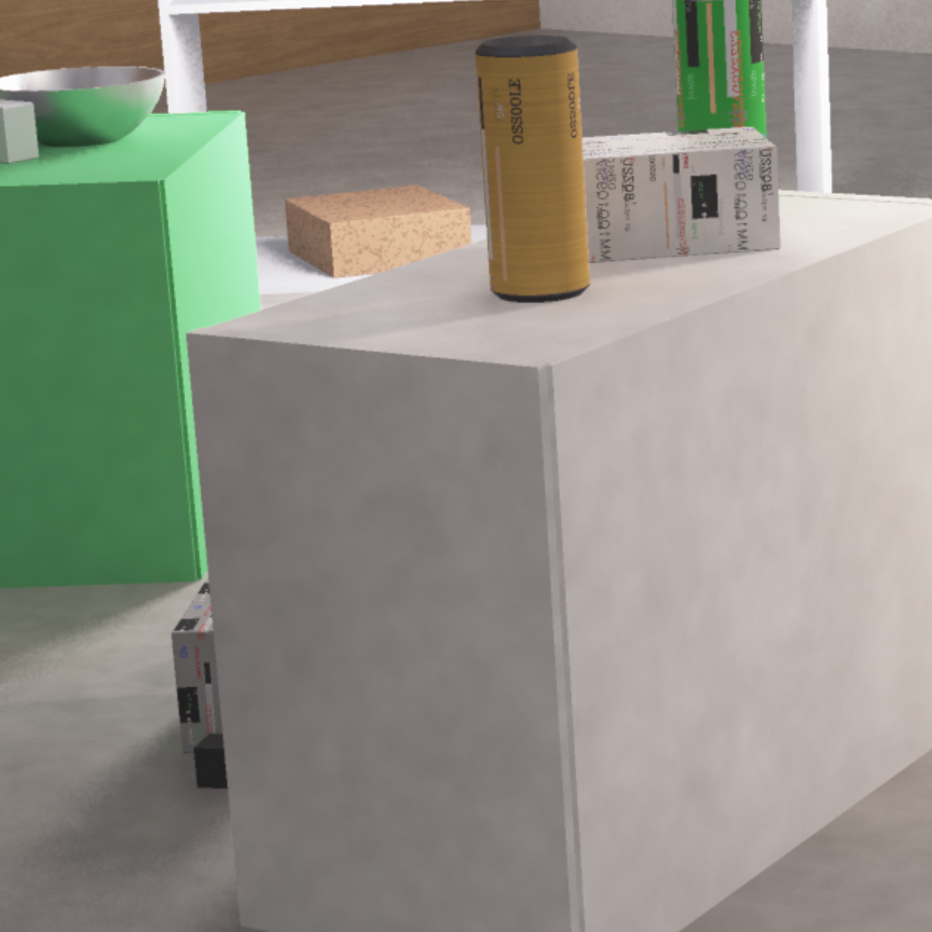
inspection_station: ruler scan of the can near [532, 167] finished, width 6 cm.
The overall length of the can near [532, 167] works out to 16 cm.
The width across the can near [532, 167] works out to 6 cm.
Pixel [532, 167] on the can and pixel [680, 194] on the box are 16 cm apart.
